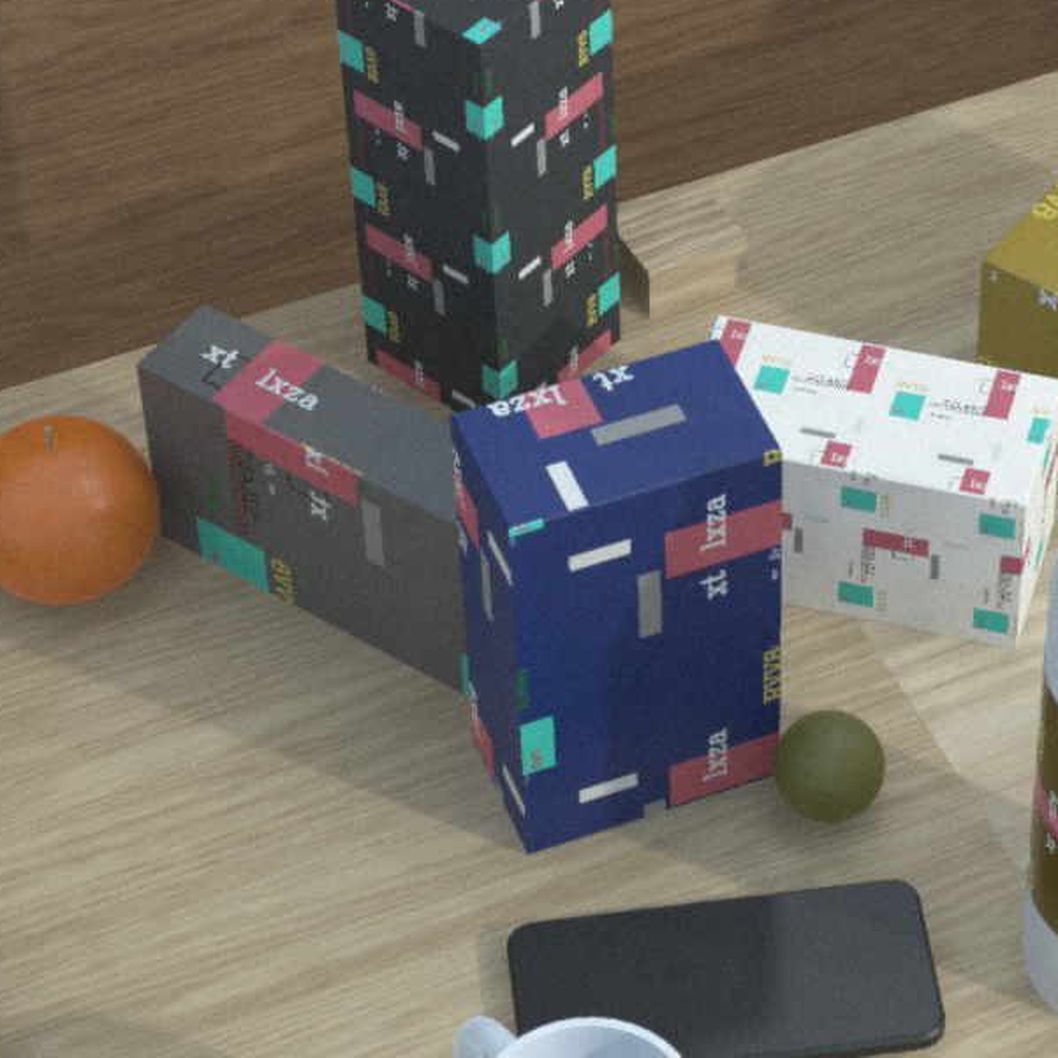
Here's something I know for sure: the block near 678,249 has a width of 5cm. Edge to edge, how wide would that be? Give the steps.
True size ≈ 5.0 cm (as stated)
So the width is 5.0 cm.
